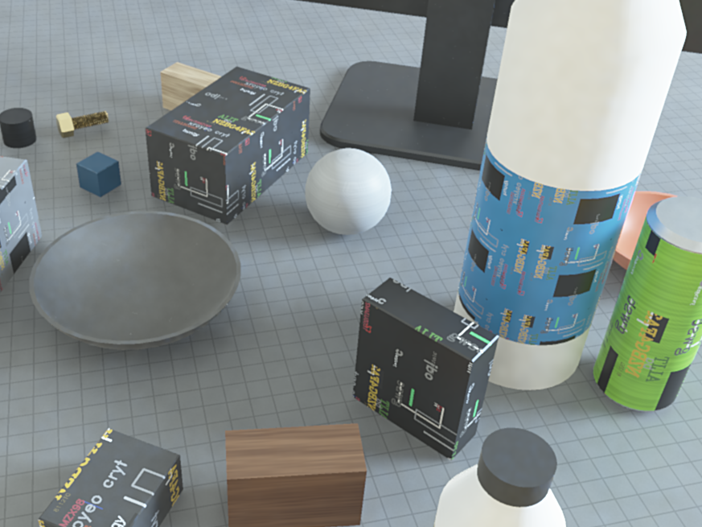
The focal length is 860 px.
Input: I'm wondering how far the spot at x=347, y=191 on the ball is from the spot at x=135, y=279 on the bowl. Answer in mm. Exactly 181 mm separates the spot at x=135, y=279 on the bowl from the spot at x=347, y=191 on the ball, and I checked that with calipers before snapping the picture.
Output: 181 mm.
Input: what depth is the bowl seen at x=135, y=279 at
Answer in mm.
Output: Roughly 666 mm.
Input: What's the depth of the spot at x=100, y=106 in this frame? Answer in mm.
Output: Roughly 882 mm.
